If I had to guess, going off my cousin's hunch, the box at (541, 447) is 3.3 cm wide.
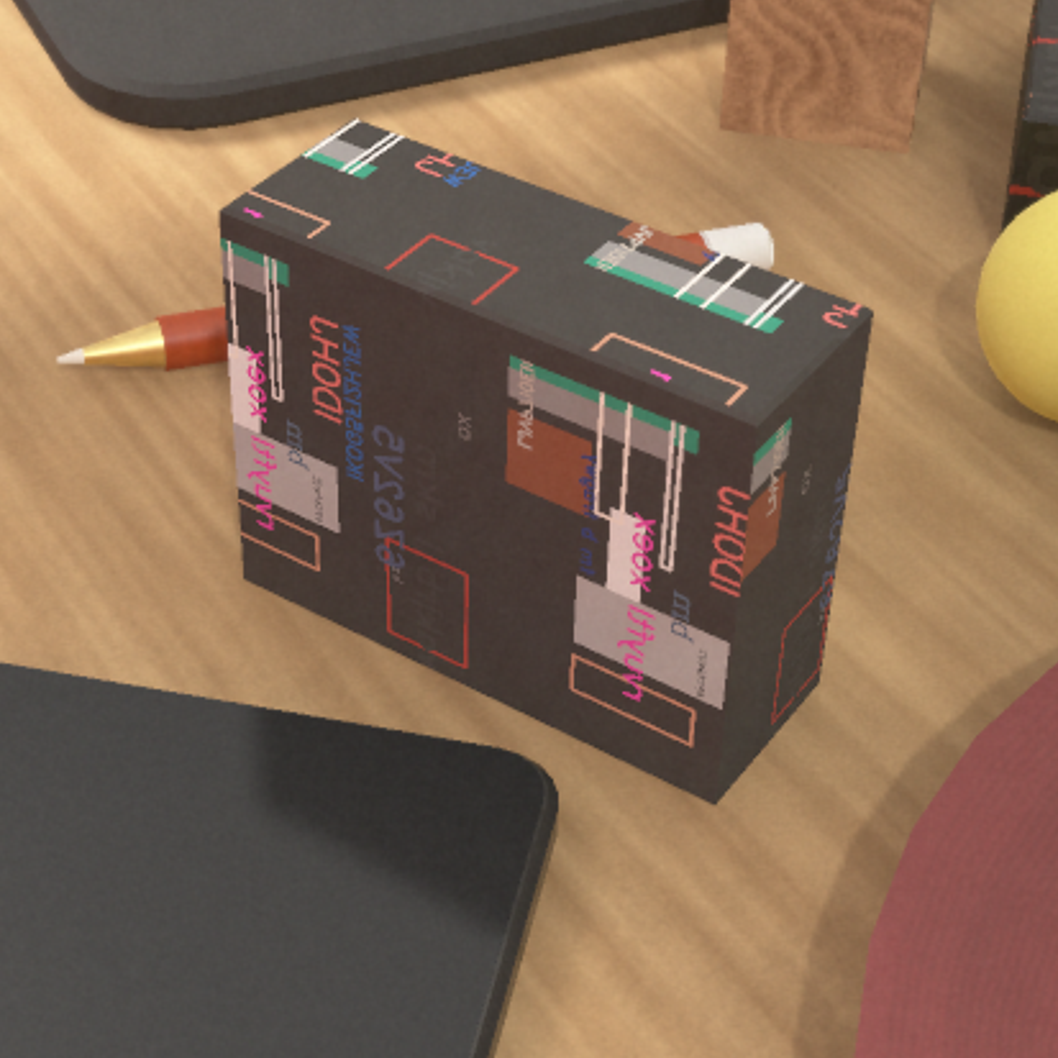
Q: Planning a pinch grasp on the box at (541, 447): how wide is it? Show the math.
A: Depth ≈ 32.6 cm
Edge pixels: (228, 348), (834, 571)
Apparent span = √((834 − 228)² + (571 − 348)²) = 646 px
Focal length ≈ 2360 px
True span = depth × apparent span / focal length = 32.6 × 646 / 2360 = 8.9 cm
